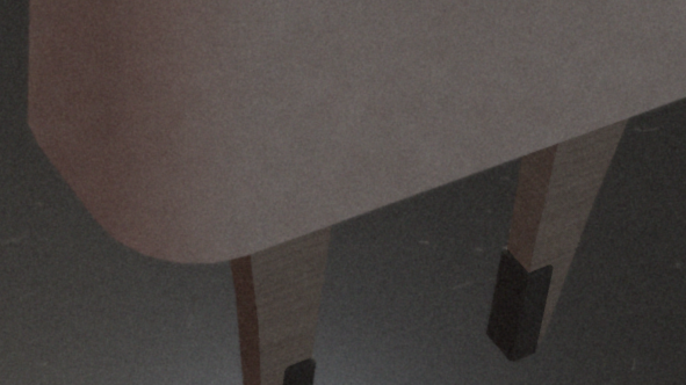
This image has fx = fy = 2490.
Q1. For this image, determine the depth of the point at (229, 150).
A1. Approx. 32.1 centimeters.

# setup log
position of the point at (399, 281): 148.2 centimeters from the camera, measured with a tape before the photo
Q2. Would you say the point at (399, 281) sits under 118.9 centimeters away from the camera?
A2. No.

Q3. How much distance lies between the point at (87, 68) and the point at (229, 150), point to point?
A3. Approx. 2.1 centimeters.

